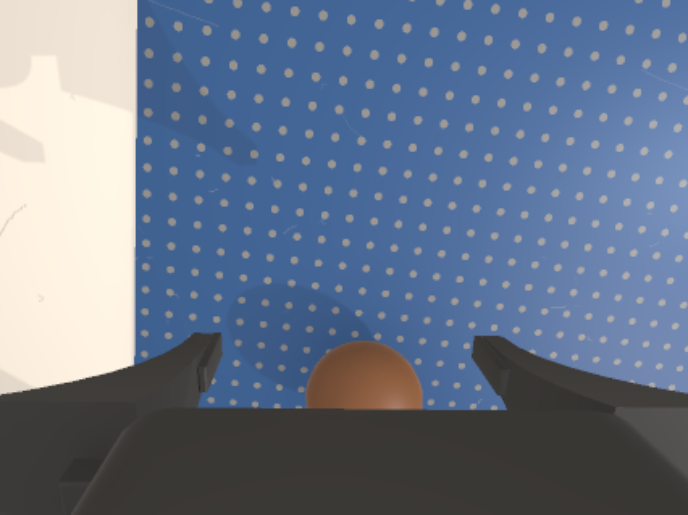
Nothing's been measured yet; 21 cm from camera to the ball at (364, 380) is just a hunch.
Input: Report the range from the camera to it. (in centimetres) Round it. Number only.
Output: 17
